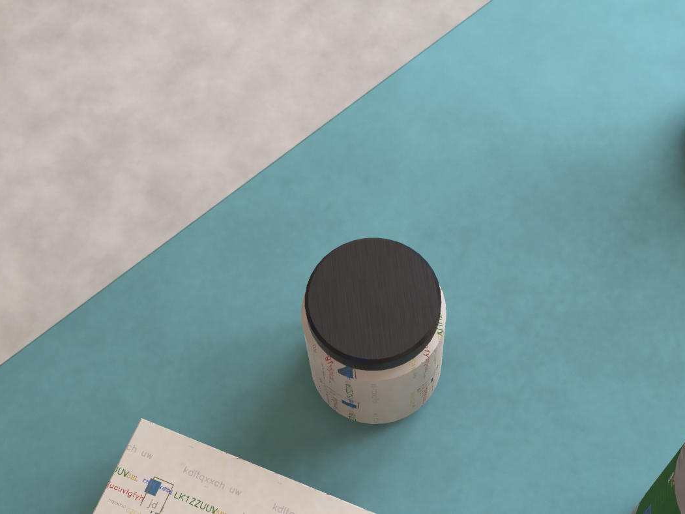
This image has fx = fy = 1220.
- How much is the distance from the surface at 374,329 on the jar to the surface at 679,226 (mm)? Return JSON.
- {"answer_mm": 251}
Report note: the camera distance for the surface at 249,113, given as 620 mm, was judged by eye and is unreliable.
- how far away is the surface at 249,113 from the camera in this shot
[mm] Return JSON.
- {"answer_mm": 1729}
